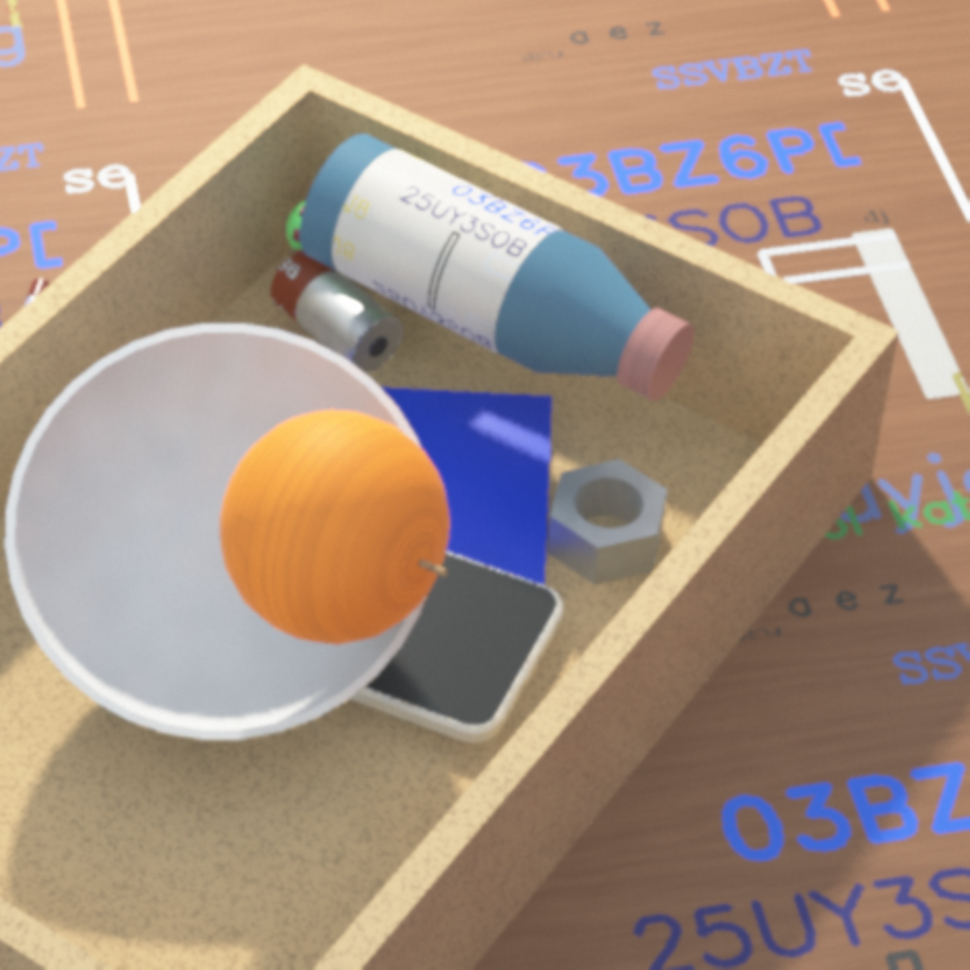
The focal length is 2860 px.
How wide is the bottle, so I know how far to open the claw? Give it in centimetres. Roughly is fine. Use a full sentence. Measured across, the bottle comes to 5 cm.
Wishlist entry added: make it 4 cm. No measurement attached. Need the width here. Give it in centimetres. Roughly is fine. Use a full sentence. Width-wise, the bottle comes in at 5 cm.
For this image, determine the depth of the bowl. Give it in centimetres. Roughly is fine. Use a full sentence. The bowl sits 100 cm from the camera.
